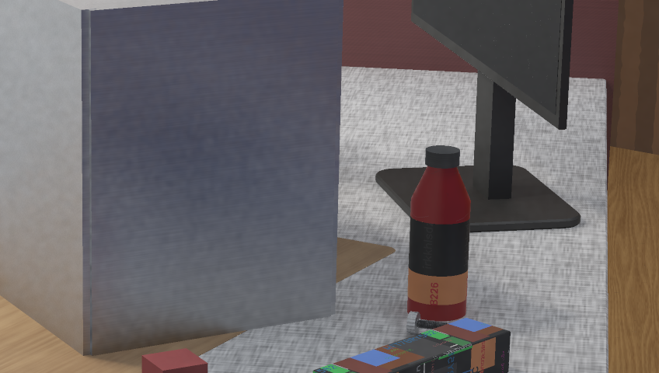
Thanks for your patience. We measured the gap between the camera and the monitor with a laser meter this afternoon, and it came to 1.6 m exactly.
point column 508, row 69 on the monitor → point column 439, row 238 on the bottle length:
0.23 m
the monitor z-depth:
1.6 m
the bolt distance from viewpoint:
1.4 m
